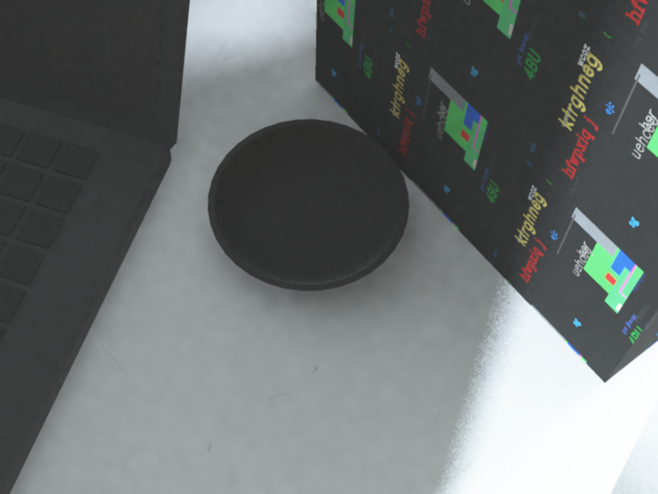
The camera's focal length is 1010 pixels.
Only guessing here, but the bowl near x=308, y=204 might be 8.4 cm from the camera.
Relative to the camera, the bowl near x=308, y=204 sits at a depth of 46.4 cm.
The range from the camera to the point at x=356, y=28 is 43.6 cm.
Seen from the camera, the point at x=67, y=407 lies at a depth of 41.8 cm.
